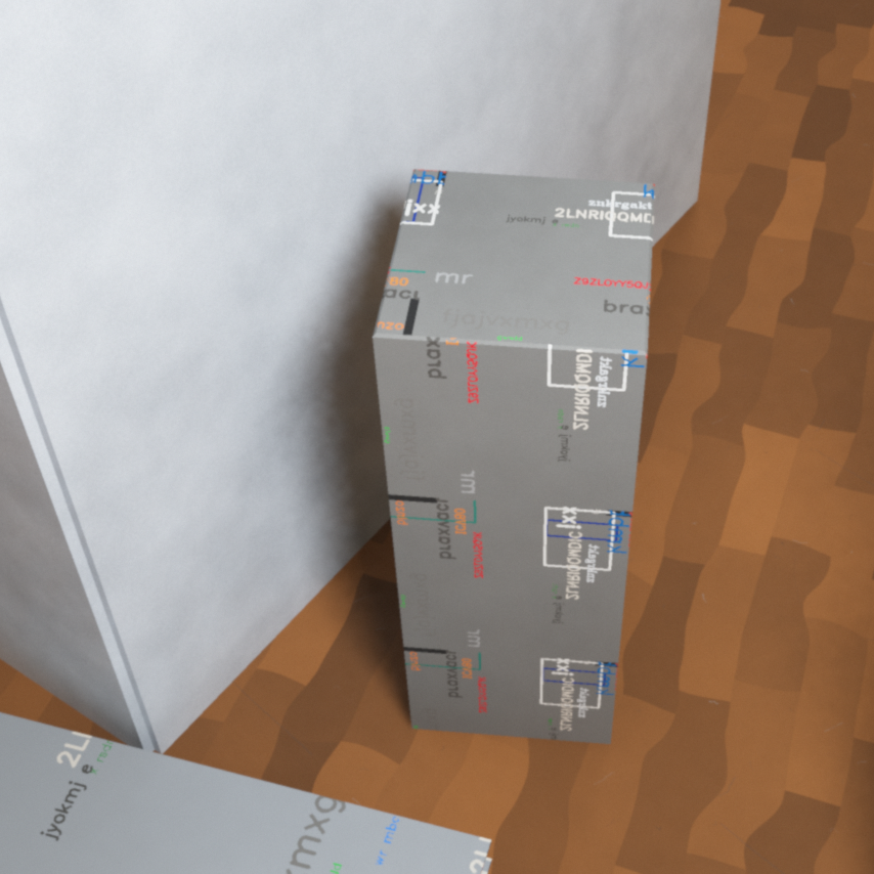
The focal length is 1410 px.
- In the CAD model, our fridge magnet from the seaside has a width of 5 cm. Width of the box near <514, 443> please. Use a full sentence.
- For the box near <514, 443>, the width is 7.1 cm.
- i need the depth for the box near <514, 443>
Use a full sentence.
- The z-distance from the camera to the box near <514, 443> is 39.4 cm.
